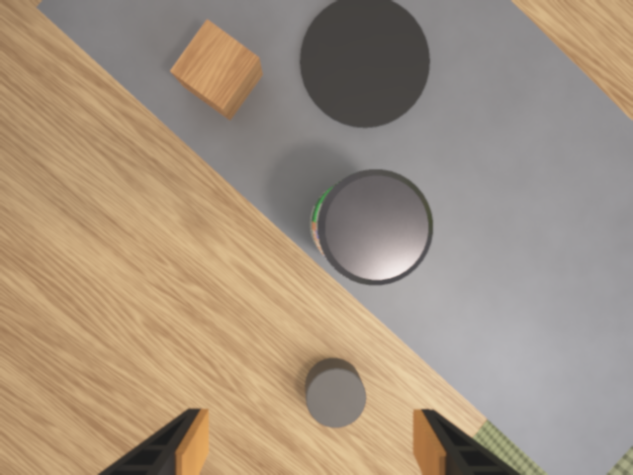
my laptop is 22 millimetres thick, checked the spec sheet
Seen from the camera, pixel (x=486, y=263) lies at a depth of 414 millimetres.
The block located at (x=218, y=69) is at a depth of 354 millimetres.
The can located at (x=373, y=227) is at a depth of 286 millimetres.
